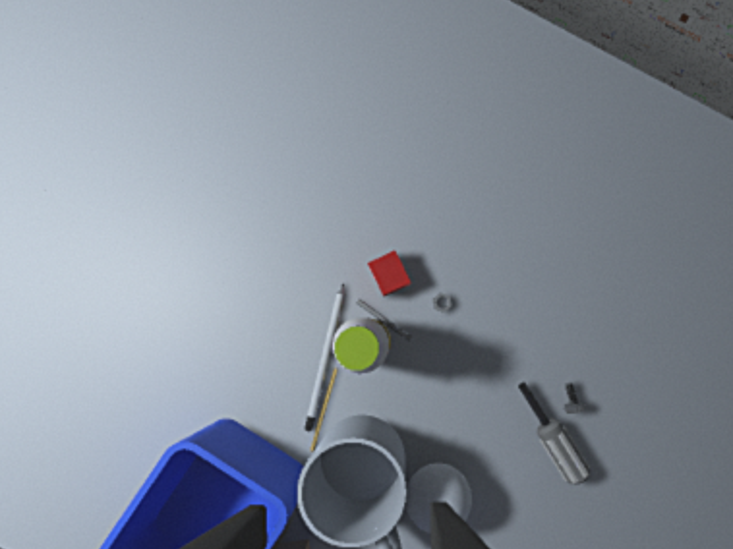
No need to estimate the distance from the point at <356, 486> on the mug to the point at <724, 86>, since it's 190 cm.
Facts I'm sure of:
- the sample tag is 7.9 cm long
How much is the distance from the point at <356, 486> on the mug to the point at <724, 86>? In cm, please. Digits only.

190

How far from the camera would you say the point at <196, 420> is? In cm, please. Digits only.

49.7

